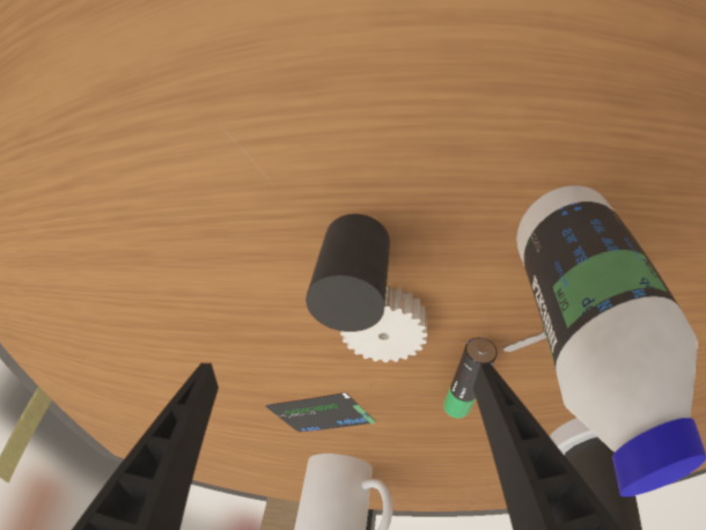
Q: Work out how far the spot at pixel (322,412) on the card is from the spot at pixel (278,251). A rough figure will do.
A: 17 centimetres
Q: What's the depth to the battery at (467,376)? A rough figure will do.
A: 22 centimetres
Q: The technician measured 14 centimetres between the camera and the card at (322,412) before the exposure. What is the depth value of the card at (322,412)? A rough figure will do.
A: 14 centimetres
